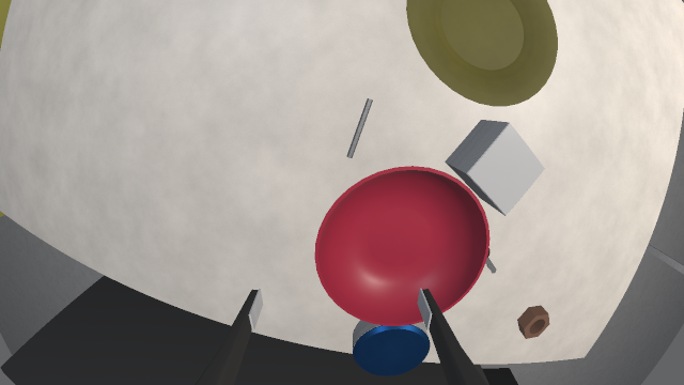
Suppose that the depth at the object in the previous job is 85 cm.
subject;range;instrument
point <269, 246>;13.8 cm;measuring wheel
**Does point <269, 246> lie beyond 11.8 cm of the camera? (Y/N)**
Y.

